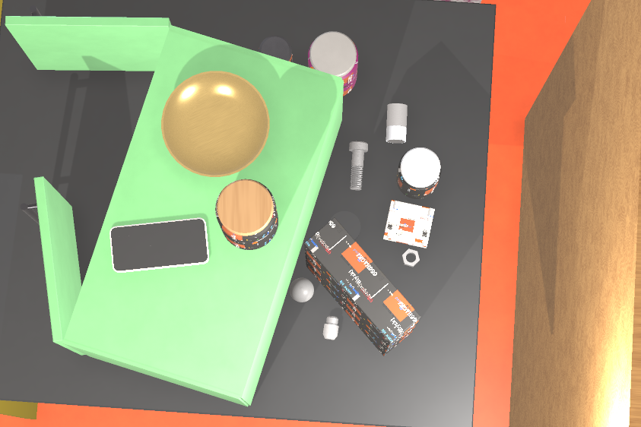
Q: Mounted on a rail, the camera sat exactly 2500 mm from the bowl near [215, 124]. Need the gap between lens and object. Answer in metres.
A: 2.5 m
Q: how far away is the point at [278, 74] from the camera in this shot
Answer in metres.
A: approximately 2.51 m
